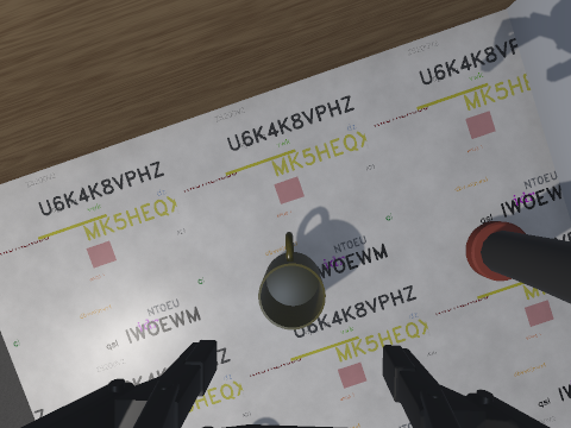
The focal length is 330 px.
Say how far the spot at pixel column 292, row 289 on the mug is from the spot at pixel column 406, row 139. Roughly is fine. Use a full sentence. The direct distance between the spot at pixel column 292, row 289 on the mug and the spot at pixel column 406, row 139 works out to 29 cm.
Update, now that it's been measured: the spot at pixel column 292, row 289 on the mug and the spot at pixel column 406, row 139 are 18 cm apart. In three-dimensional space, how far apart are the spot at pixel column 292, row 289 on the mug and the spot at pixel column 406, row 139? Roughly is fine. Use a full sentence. Measured in 3D, the distance from the spot at pixel column 292, row 289 on the mug to the spot at pixel column 406, row 139 is 18 cm.
